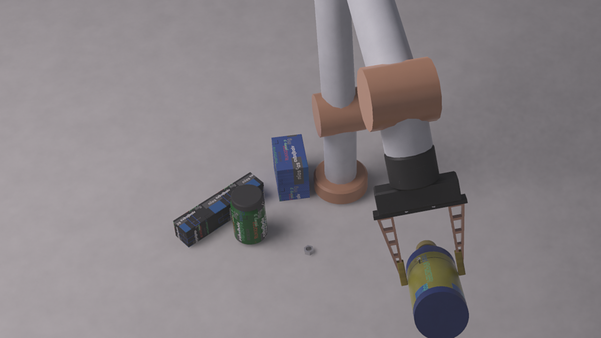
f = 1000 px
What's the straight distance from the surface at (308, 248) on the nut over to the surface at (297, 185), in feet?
0.4 feet or so.
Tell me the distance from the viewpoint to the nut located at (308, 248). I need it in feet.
Its depth is about 5.9 feet.
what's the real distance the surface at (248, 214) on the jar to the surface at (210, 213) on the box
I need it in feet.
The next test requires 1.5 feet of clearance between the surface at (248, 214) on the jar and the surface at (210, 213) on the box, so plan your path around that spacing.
I get 0.3 feet.
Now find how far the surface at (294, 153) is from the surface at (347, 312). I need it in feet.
About 1.1 feet, straight-line.
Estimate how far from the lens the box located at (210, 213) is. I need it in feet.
It's 5.9 feet away.
